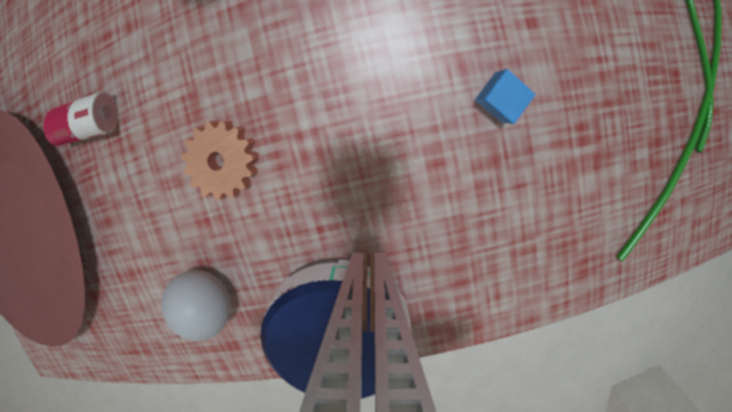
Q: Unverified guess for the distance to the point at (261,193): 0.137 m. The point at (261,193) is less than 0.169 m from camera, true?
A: nope
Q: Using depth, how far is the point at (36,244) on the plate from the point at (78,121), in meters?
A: 0.138 m
